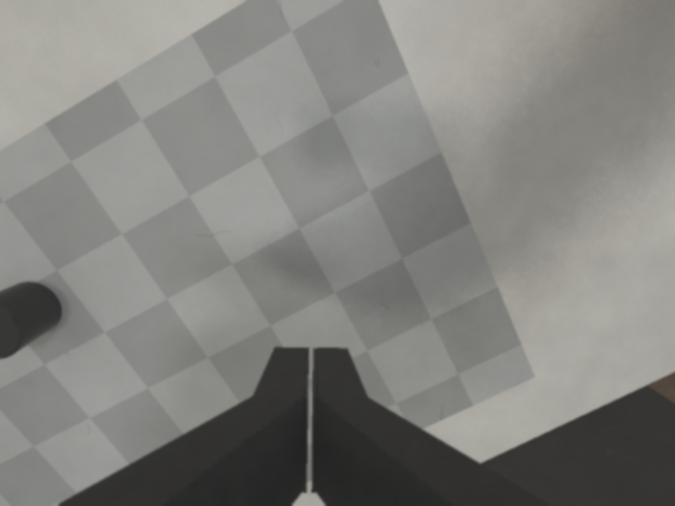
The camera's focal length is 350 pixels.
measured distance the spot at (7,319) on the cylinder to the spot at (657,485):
24.5 inches
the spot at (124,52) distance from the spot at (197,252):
3.9 inches
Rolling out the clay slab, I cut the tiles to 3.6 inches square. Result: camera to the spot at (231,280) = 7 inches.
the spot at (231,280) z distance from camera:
7 inches
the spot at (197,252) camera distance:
6.8 inches
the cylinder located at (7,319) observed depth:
5.6 inches
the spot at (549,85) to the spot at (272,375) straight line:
7.4 inches
